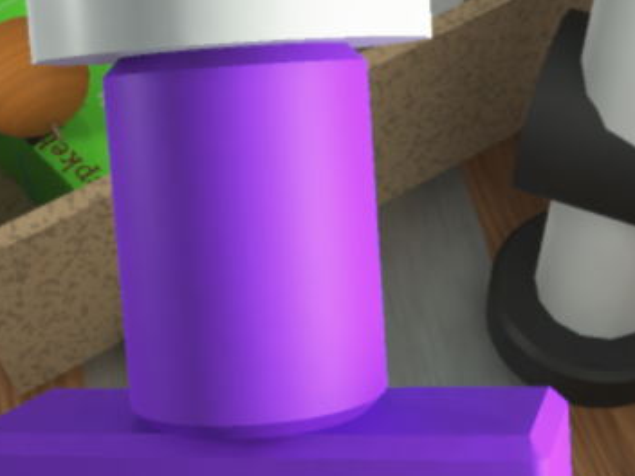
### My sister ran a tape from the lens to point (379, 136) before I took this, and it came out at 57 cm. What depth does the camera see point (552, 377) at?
53.3 cm

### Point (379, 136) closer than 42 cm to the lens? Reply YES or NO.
NO

